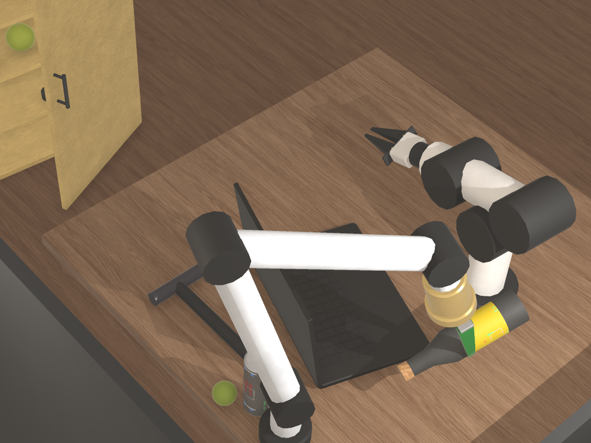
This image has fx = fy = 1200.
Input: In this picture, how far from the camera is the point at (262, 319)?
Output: 1.72 m.
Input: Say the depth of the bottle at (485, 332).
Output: 1.98 m.
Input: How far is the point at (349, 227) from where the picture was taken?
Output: 2.33 m.
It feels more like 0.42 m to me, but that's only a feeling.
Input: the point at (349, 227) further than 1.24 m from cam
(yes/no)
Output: Yes.
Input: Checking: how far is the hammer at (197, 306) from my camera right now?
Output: 2.17 m.
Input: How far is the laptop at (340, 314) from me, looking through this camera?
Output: 2.18 m.
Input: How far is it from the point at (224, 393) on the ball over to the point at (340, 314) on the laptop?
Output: 0.28 m.
